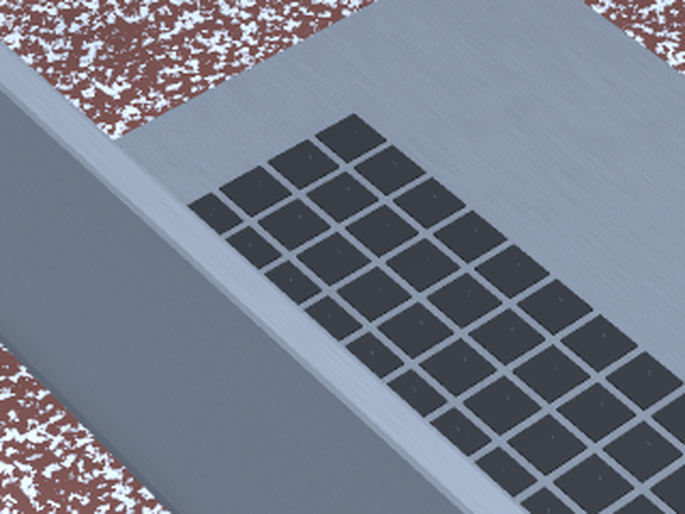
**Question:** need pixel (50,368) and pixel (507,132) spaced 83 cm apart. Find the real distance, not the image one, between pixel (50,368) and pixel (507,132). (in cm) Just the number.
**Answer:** 17.6

